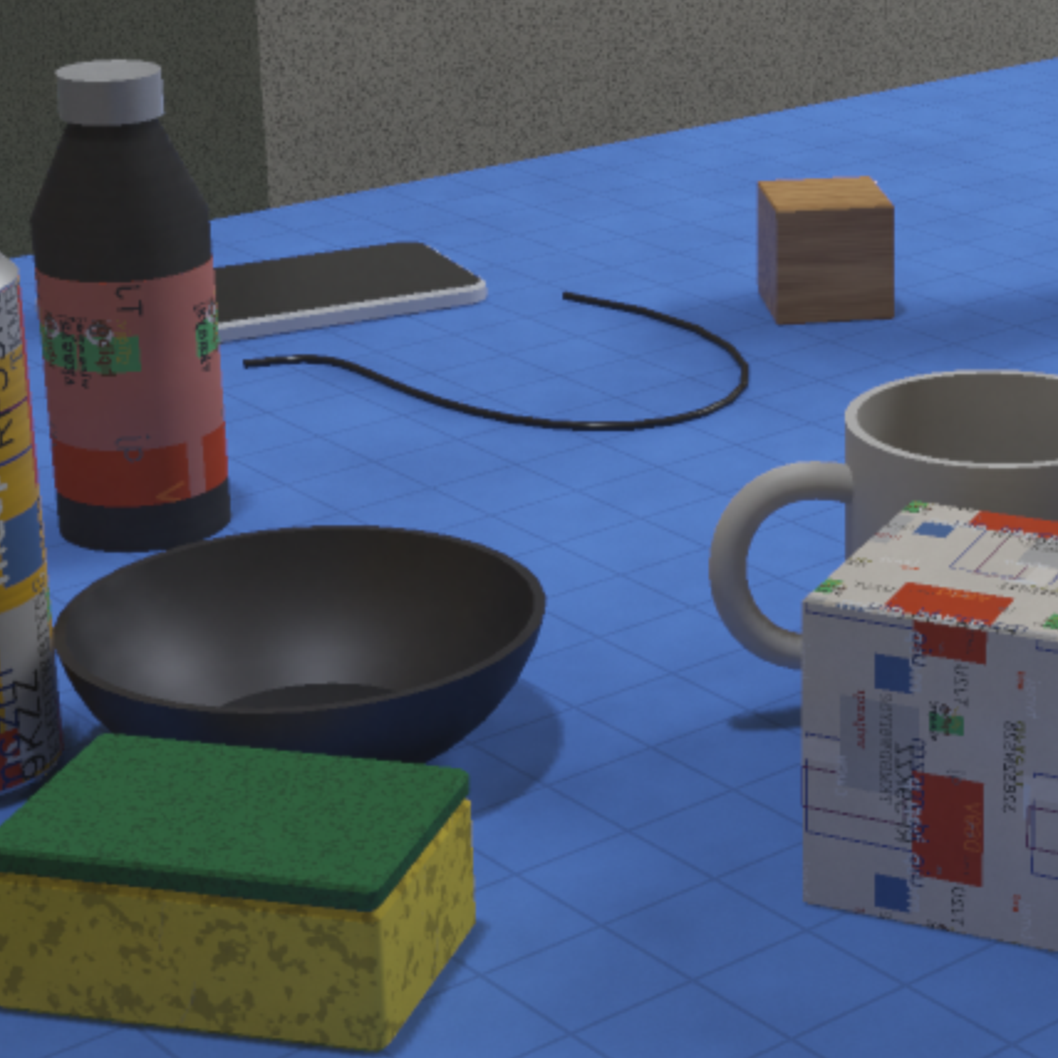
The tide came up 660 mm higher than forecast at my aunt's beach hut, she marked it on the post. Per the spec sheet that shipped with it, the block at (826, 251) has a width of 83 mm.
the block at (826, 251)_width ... 83 mm.
